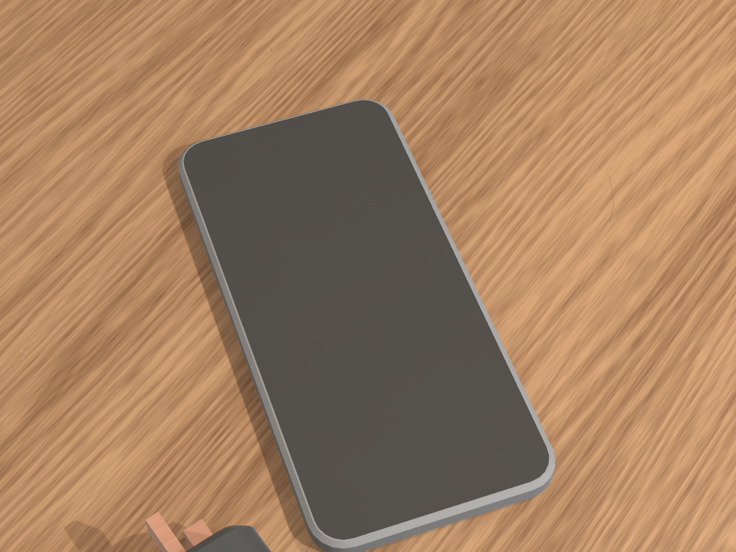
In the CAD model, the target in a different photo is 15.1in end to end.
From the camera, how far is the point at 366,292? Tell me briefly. Close to 18.8in.
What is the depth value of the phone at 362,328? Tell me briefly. Approximately 18.5in.
